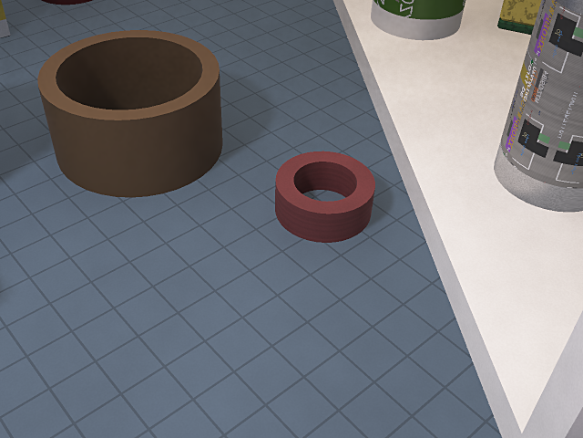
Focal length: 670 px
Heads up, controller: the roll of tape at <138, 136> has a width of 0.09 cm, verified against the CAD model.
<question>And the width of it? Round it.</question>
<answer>It looks closer to 0.09 meters, so I'd double-check that 0.09 cm.</answer>
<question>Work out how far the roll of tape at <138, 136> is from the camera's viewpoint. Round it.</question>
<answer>Roughly 0.33 meters.</answer>
